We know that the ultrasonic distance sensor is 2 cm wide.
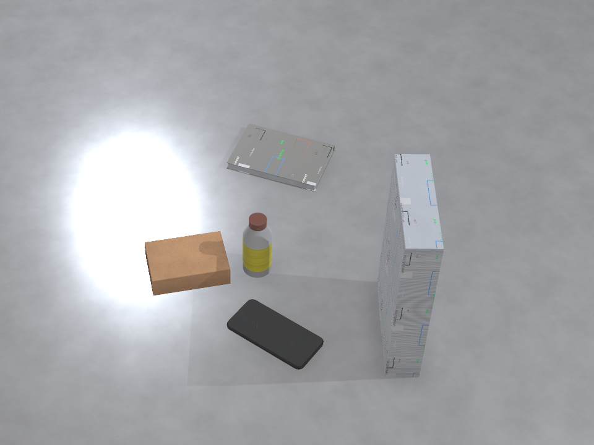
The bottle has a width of 5 cm.
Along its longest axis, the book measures 18 cm.
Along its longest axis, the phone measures 15 cm.
